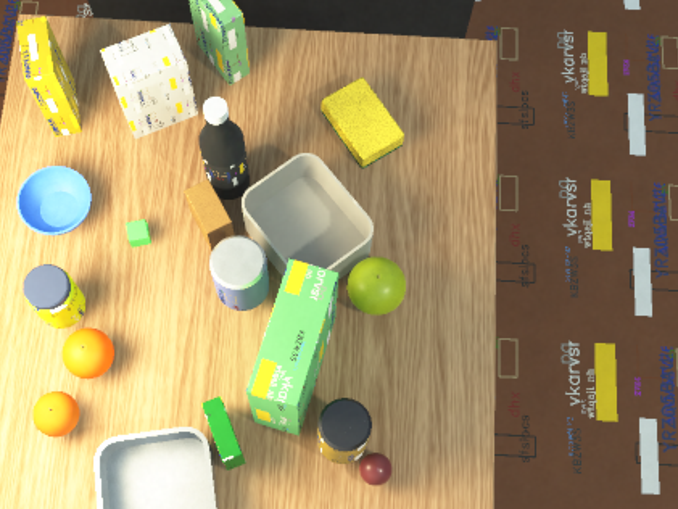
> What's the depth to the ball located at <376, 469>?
4.5 ft
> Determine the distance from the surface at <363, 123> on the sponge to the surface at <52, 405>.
1.9 ft
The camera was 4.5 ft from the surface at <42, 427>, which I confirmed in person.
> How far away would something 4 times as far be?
18 ft
